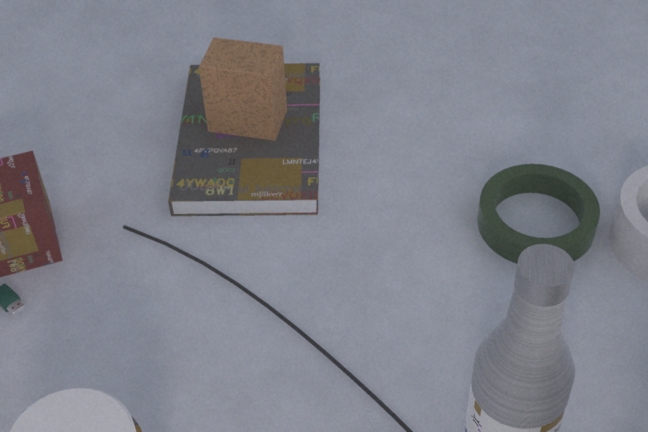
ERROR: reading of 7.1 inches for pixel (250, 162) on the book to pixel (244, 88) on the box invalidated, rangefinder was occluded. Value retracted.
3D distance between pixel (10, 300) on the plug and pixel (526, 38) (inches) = 23
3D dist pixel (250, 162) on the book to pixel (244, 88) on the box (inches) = 2.7
